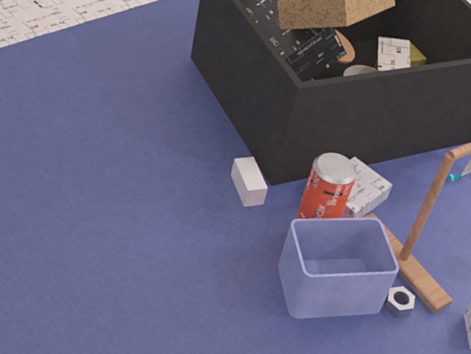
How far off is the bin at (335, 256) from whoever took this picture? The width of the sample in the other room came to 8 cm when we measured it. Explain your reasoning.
True span ≈ 14.0 cm
Edges: (279, 270), (396, 262)
Span in pixels = √((396 - 279)² + (270 - 262)²) = 117 px
Focal length ≈ 740 px
Distance from the camera = focal length · true span / span in pixels = 740 · 14.0 / 117 = 88.5 cm
